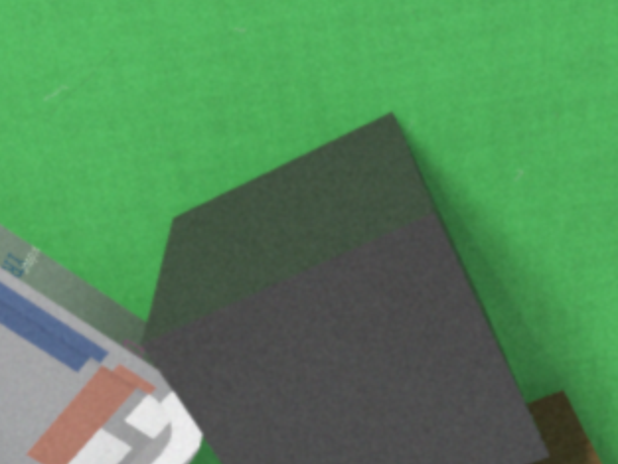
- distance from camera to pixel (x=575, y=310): 174 mm
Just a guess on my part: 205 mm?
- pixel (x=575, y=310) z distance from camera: 174 mm
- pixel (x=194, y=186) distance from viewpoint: 160 mm
